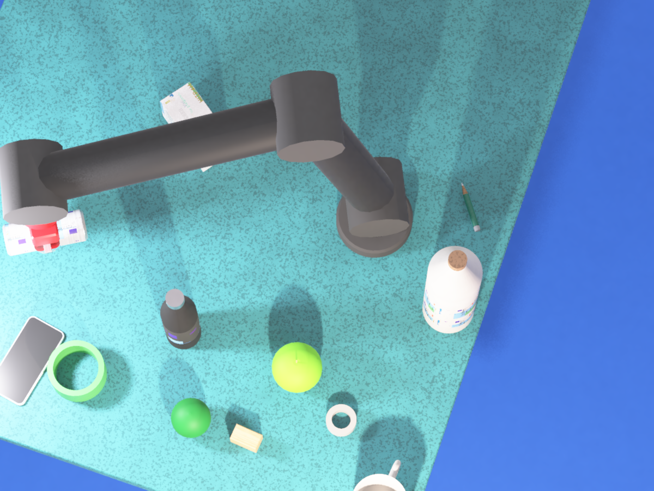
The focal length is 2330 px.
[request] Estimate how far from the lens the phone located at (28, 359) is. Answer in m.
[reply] It's roughly 3.92 m from the lens.
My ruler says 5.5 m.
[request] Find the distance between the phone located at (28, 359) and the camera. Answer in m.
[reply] That's given as 5.5 m.
